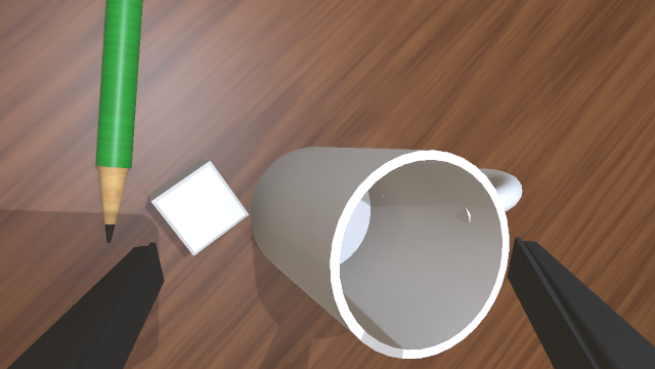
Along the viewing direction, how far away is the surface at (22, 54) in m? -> approx. 0.191 m
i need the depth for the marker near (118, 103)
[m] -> approx. 0.193 m
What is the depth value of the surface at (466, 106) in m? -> approx. 0.277 m
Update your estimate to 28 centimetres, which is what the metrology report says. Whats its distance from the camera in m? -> 0.28 m
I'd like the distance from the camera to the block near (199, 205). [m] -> approx. 0.197 m
